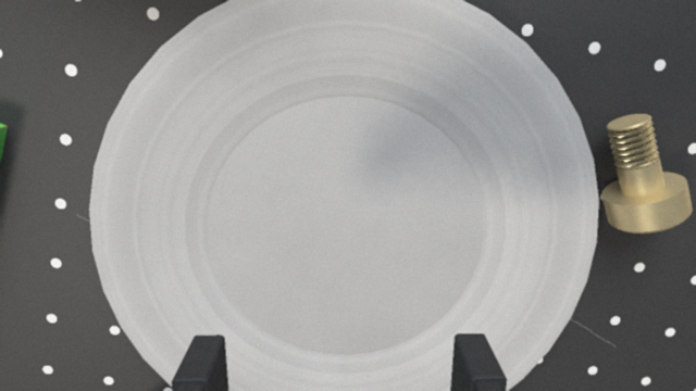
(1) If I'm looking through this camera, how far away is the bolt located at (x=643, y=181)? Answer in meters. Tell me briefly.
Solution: About 0.246 metres from the camera.
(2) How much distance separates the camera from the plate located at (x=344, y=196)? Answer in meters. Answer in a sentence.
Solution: The depth is 0.27 metres.
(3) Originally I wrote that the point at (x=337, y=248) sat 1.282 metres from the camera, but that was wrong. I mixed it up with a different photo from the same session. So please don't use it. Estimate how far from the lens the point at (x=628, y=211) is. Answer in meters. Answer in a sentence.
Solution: I'd say 0.248 metres.
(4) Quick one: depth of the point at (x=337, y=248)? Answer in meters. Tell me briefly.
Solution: Looks like 0.279 metres.
